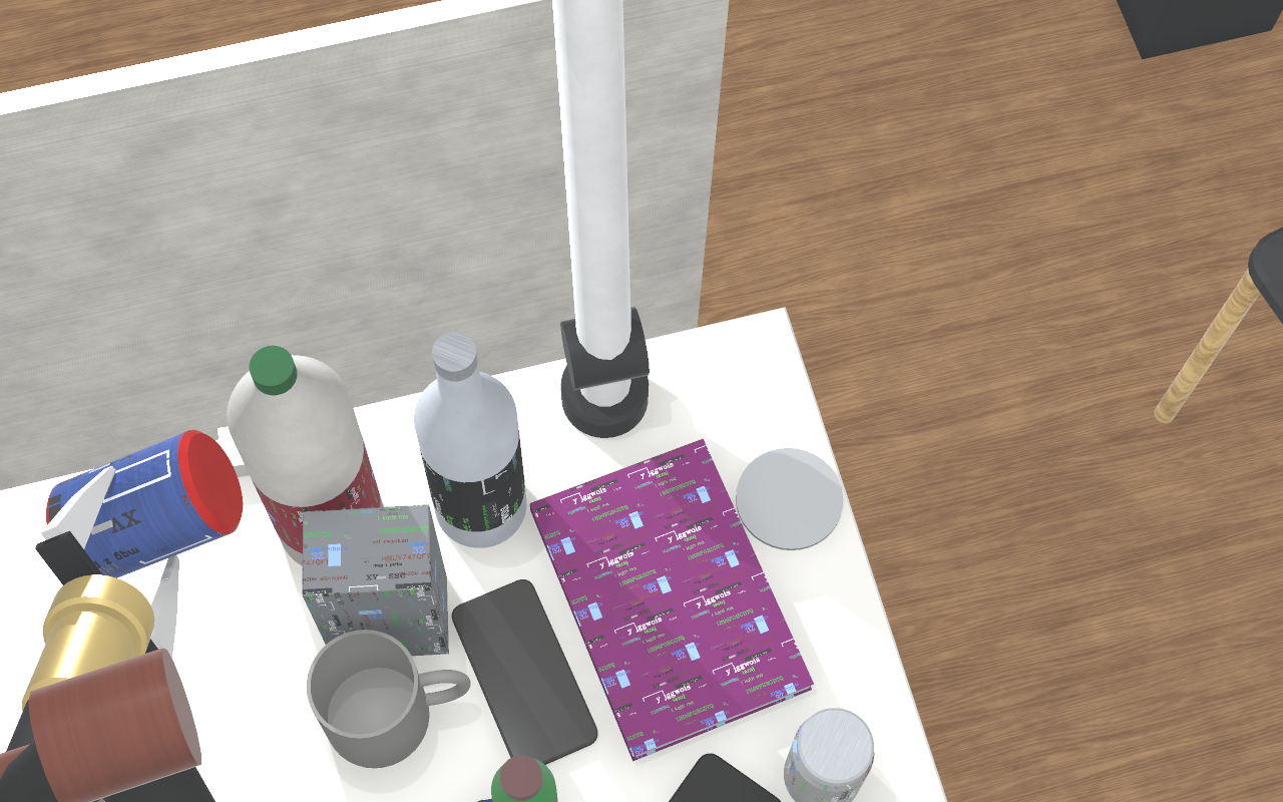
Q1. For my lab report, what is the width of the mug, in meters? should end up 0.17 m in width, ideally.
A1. 0.1 m

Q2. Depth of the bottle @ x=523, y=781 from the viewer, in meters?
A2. 1.36 m

